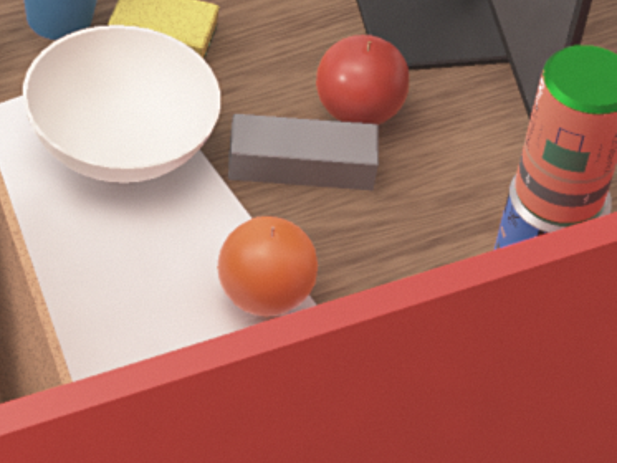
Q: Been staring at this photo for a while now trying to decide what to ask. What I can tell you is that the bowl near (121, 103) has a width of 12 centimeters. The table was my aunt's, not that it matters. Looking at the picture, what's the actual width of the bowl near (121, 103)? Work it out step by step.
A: Physical size = 12.0 cm (given)
There's nothing to calculate: the width is 12.0 cm.
